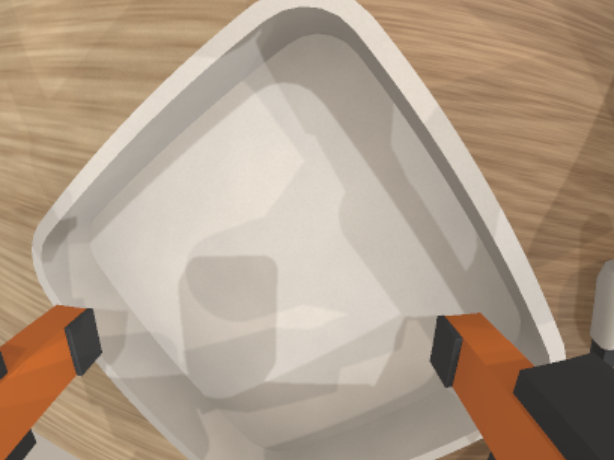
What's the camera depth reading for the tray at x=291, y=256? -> 12.5 centimeters
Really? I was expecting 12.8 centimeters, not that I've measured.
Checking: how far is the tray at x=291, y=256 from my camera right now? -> 12.5 centimeters
